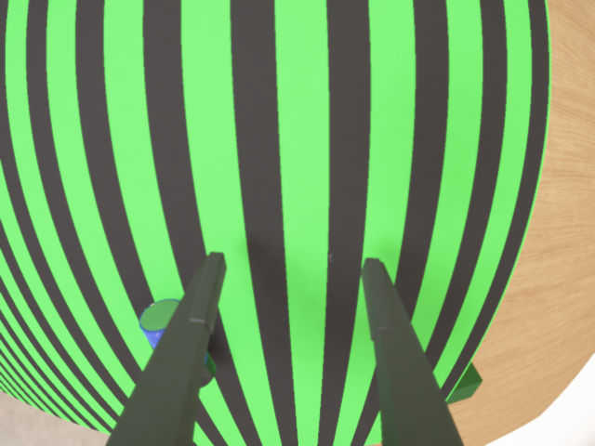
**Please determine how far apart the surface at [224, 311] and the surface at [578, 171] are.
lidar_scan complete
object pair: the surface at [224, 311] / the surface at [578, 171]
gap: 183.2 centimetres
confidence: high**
183.2 centimetres

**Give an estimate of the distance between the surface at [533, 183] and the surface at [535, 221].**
around 144.7 centimetres

